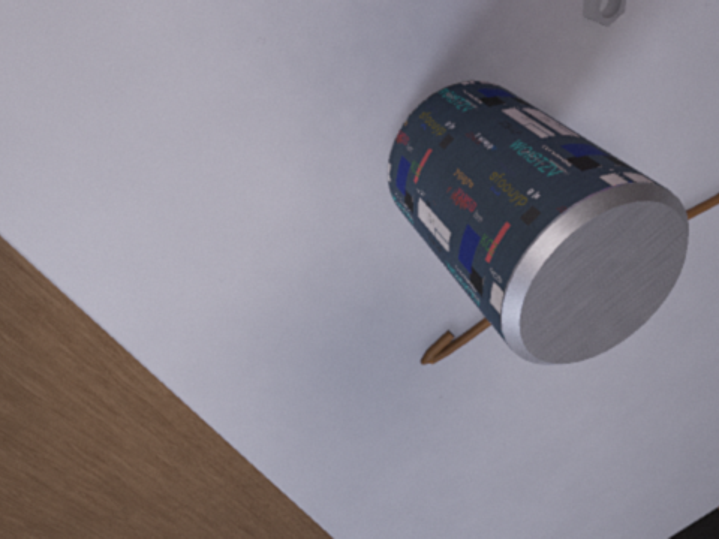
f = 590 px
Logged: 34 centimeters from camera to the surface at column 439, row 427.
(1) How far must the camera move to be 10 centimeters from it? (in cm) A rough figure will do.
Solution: 24
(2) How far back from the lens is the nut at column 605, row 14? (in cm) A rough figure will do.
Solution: 22
